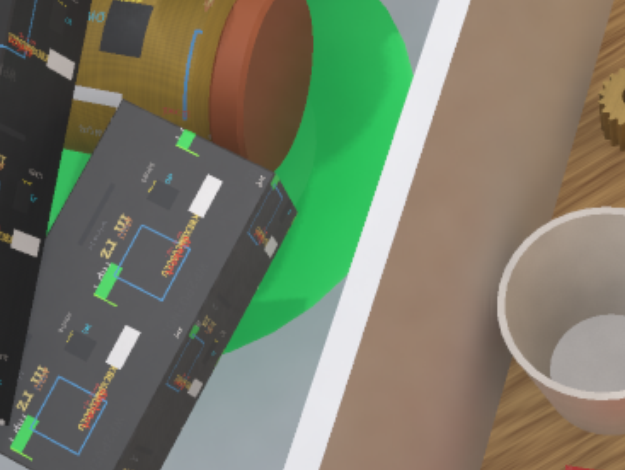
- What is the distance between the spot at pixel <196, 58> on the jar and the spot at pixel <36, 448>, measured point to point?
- 0.165 meters.
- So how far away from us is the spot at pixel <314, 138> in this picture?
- 0.662 meters.
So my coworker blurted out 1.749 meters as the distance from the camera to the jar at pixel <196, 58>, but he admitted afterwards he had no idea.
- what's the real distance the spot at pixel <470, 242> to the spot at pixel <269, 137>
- 0.124 meters.
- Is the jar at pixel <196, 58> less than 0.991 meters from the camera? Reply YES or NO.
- YES.
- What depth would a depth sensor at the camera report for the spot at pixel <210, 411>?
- 0.67 meters.
